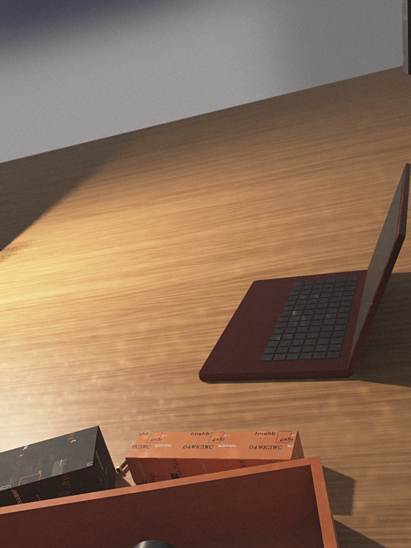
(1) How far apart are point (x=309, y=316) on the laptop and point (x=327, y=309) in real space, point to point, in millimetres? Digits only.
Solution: 32
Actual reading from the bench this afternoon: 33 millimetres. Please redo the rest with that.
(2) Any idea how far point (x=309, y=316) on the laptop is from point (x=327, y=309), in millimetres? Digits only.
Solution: 33
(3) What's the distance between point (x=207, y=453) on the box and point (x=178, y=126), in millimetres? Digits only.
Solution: 4097
